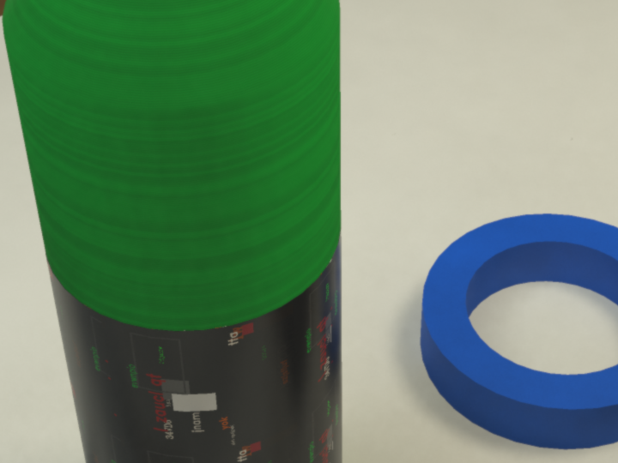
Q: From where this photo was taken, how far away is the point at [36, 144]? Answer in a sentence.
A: The camera is separated from the point at [36, 144] by 385 millimetres.
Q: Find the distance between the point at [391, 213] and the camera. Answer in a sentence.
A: The point at [391, 213] sits 673 millimetres from the camera.
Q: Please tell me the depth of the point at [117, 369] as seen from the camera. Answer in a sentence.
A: In camera coordinates, the point at [117, 369] has a depth of 425 millimetres.
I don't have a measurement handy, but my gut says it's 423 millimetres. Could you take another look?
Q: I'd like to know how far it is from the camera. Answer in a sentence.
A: The point at [117, 369] is at a depth of 425 millimetres.
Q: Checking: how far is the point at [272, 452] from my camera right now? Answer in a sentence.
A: The distance from the camera to the point at [272, 452] is 452 millimetres.
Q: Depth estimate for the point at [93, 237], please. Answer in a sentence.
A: The range from the camera to the point at [93, 237] is 391 millimetres.
